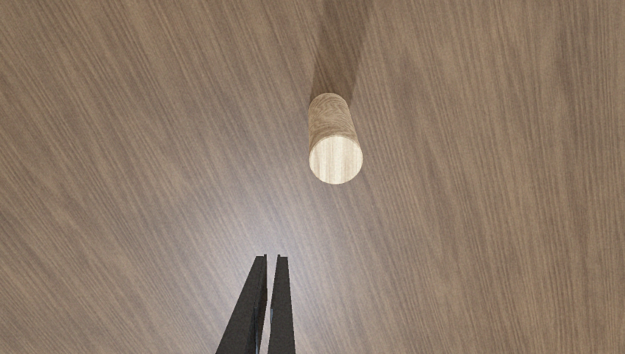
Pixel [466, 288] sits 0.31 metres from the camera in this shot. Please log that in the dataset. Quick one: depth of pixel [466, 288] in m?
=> 0.31
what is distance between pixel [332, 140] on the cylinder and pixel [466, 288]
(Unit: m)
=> 0.183
